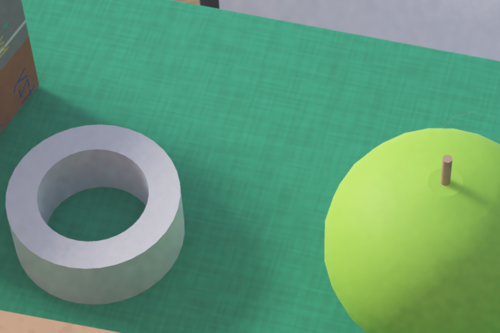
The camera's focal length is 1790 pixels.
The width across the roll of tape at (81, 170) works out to 1.9 inches.
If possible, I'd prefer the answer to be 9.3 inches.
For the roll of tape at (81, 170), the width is 1.9 inches.
